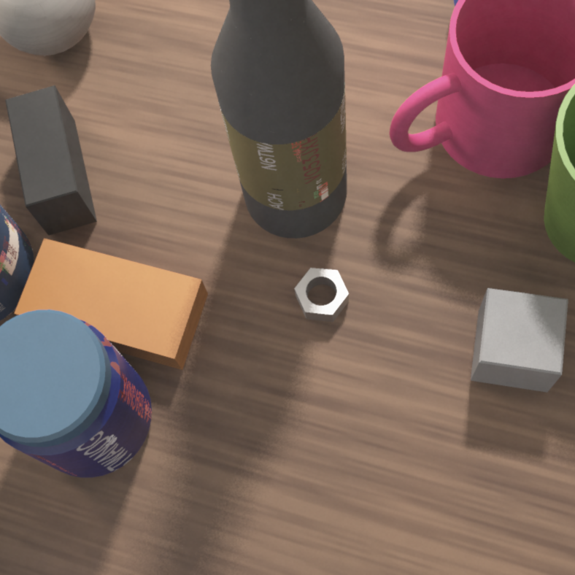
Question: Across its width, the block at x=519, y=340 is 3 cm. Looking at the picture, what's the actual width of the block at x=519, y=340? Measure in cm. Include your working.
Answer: Physical span = 3.0 cm (as stated)
Answer: 3.0 cm
